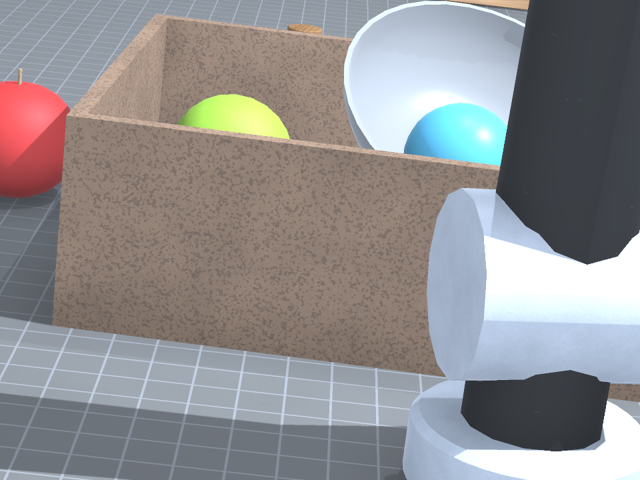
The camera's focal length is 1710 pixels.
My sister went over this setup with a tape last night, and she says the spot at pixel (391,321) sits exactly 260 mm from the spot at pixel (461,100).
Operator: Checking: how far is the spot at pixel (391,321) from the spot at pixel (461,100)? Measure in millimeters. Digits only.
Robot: 260
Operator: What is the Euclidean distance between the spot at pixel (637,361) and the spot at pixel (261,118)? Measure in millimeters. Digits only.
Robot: 546
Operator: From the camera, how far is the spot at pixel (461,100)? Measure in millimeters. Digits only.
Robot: 1387
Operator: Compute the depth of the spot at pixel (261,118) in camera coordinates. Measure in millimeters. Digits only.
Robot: 1449
